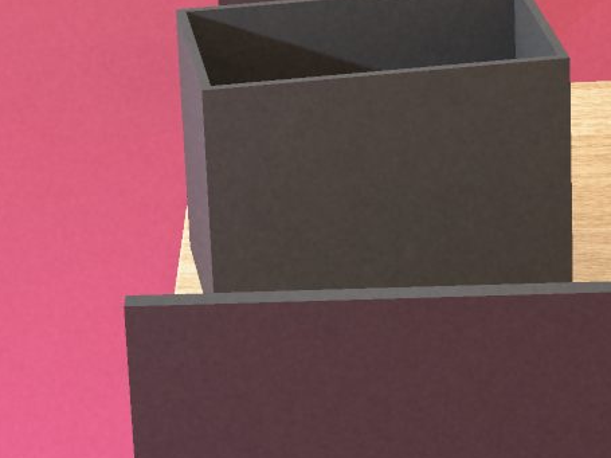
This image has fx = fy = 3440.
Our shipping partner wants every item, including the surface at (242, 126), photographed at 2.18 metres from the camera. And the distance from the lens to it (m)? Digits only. 2.76
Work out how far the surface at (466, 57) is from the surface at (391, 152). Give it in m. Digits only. 0.22
